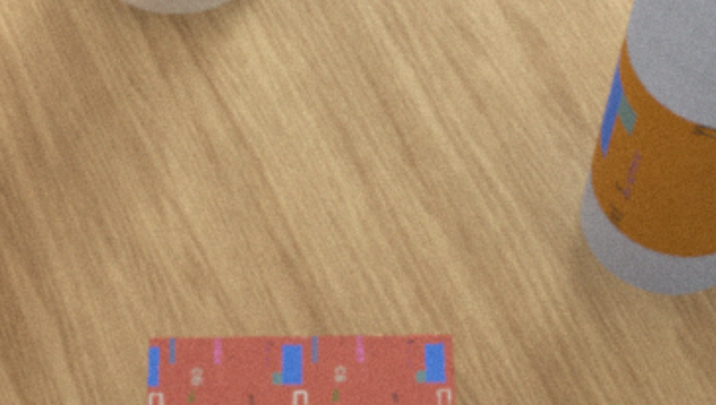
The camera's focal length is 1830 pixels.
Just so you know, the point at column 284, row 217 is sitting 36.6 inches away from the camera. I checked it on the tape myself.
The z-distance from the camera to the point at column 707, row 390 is 34.9 inches.
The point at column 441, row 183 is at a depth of 37.1 inches.
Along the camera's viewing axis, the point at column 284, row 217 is 36.6 inches out.
